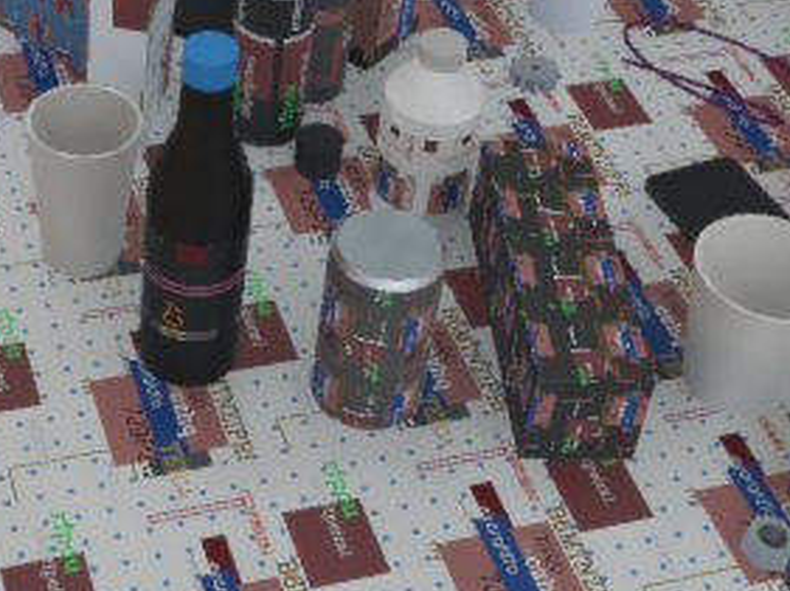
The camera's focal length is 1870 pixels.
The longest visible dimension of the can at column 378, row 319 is 13 cm.
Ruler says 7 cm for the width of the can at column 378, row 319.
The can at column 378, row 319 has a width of 7 cm.
